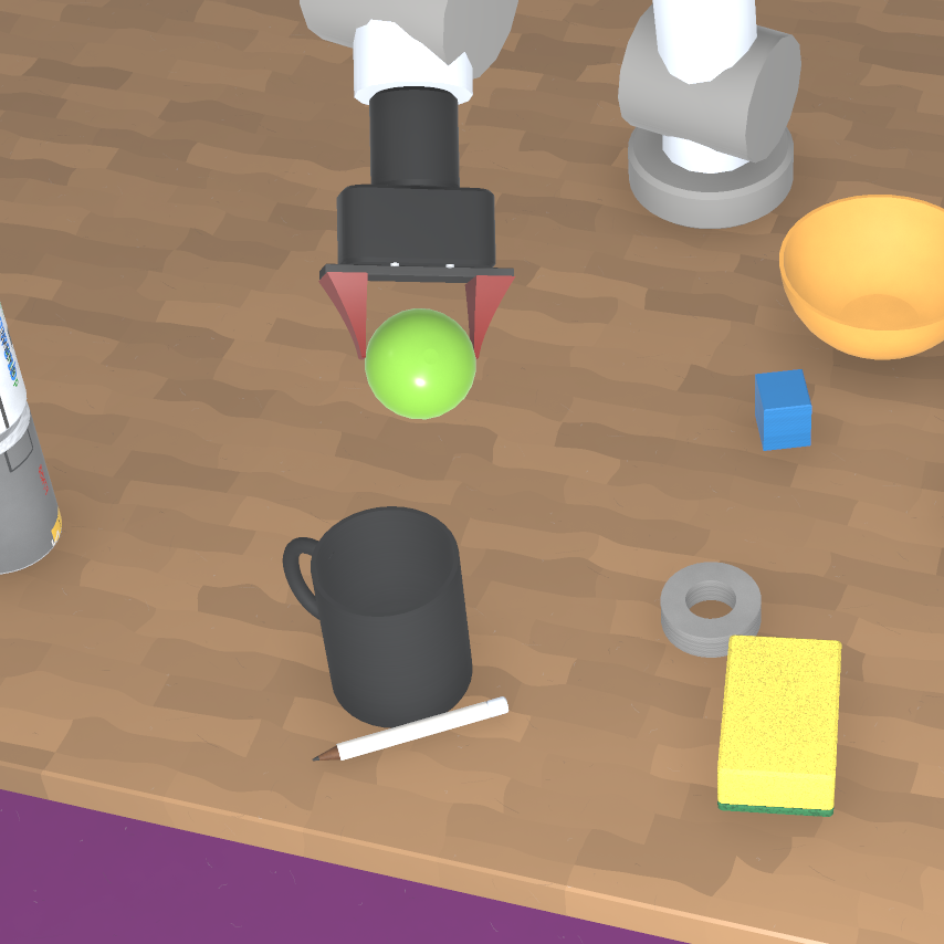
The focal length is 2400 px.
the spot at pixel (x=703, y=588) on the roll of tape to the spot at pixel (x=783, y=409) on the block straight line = 0.15 meters.
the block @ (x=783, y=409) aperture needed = 0.04 meters.
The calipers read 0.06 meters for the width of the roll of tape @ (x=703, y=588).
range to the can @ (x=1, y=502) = 1.46 meters.
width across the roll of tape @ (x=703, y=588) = 0.06 meters.
